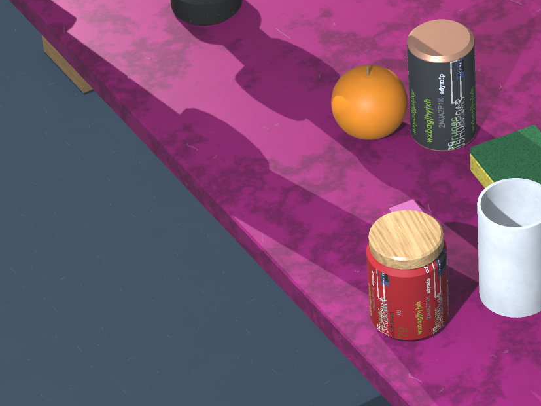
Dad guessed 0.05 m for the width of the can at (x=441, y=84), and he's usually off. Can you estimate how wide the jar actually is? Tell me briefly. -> Width-wise, the jar comes in at 0.07 m.
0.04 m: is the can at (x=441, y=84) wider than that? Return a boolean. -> true
